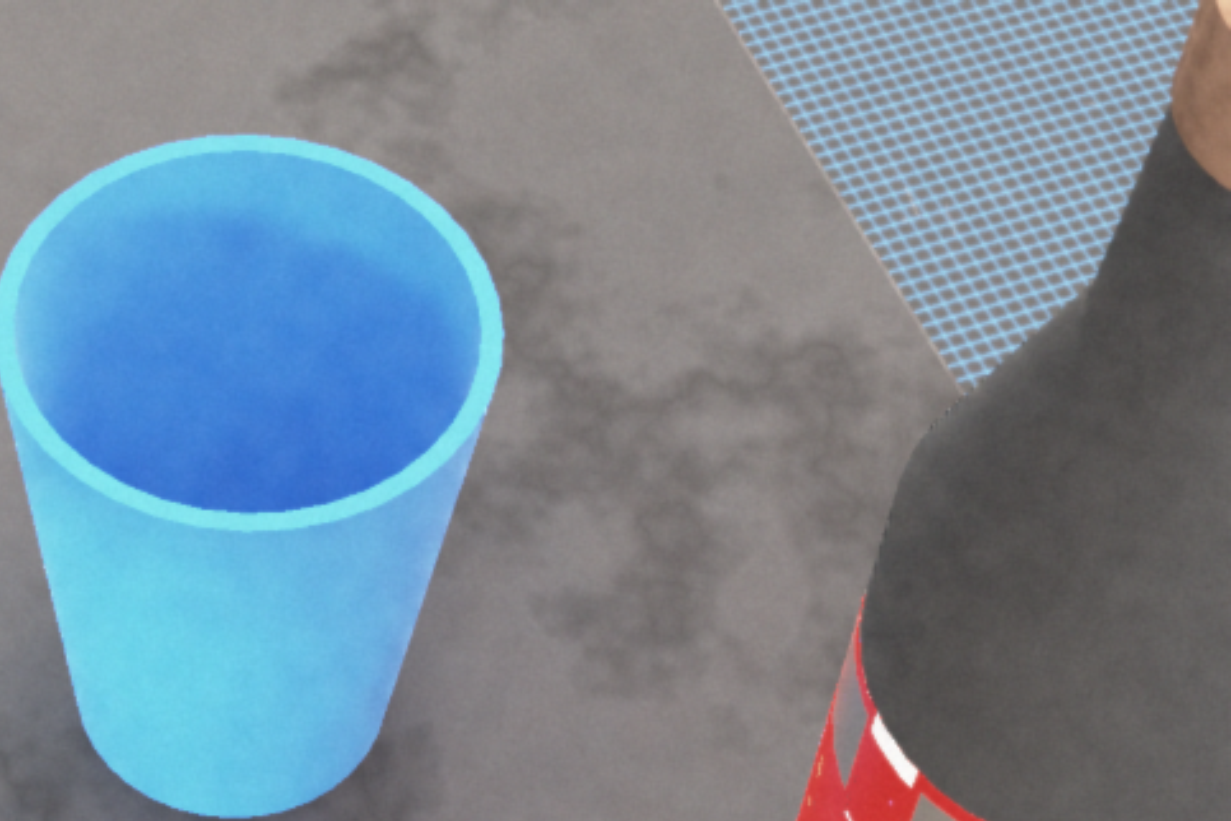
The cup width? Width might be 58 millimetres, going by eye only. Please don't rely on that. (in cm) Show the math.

Depth: about 51.0 cm
Opposite edges: (4, 394), (442, 540)
Apparent span = sqrt((442 - 4)^2 + (540 - 394)^2) = 462 px
Focal length: about 3570 px
Physical span = depth * apparent span / focal length = 51.0 * 462 / 3570 = 6.6 cm
